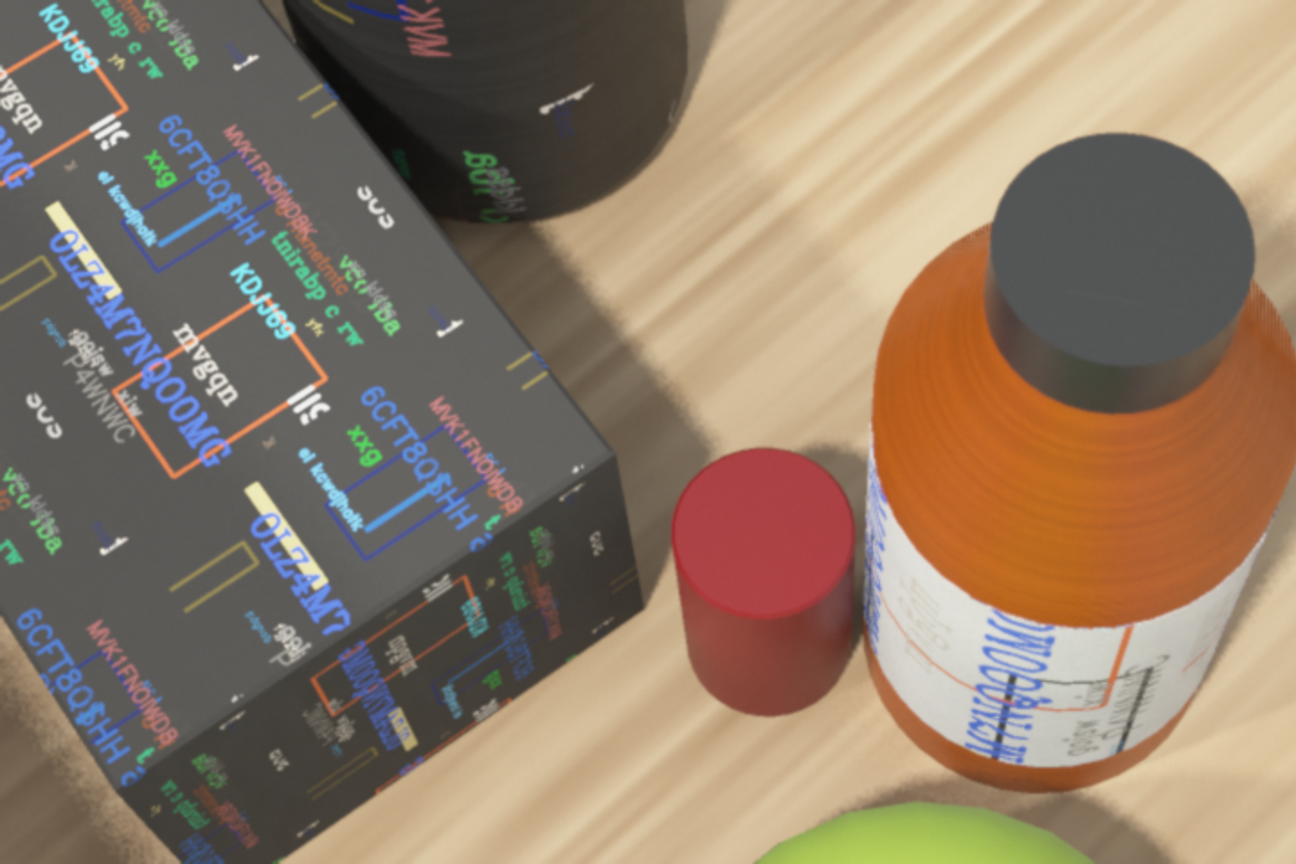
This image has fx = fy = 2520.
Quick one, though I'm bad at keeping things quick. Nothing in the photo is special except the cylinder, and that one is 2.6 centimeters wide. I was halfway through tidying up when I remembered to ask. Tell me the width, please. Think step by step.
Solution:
Physical size = 2.6 cm (as stated)
So the width is 2.6 cm.
